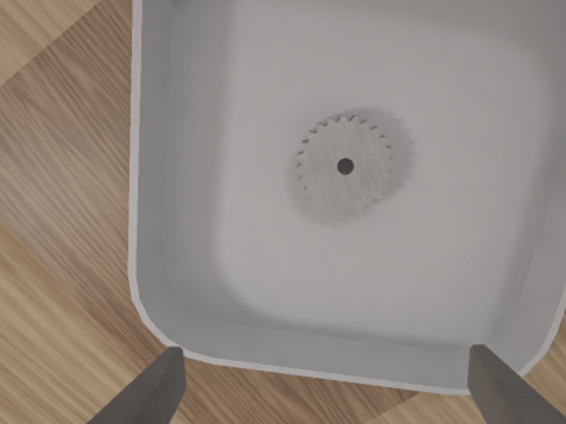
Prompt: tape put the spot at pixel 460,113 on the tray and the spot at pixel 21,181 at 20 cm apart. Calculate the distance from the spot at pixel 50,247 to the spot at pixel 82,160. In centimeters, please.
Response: The distance from the spot at pixel 50,247 to the spot at pixel 82,160 is 4.7 cm.

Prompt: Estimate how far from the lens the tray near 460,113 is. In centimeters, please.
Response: The scene depth at the tray near 460,113 is 19.3 cm.

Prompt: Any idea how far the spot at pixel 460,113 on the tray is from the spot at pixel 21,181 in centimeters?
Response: The 3D distance between the spot at pixel 460,113 on the tray and the spot at pixel 21,181 comes to 20 cm.

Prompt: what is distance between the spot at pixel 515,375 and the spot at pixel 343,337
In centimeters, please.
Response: A straight line from the spot at pixel 515,375 to the spot at pixel 343,337 would be 14.5 cm long.

